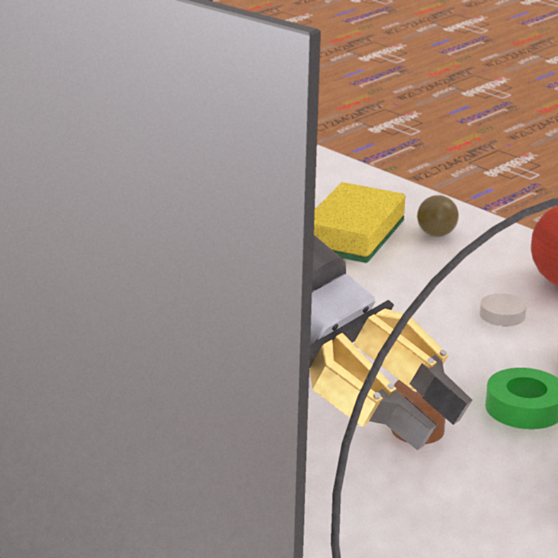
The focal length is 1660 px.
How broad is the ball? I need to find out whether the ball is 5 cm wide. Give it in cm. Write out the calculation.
Distance ≈ 156.4 cm
Opposite edges: (417, 215), (458, 215)
Size in pixels = 458 - 417 = 41 px
Physical size = distance · size in pixels / focal length = 156.4 · 41 / 1660 = 3.9 cm
